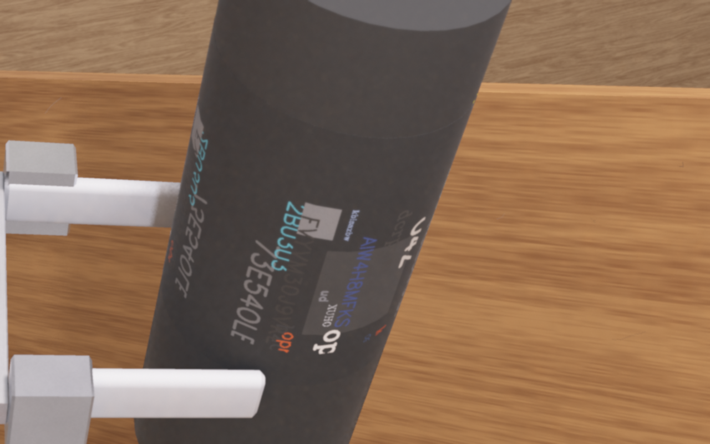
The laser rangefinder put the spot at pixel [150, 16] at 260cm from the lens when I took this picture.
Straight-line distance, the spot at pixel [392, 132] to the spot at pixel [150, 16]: 222.3cm.
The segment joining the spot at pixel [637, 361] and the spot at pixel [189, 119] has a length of 31.4cm.
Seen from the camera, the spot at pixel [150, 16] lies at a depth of 260cm.
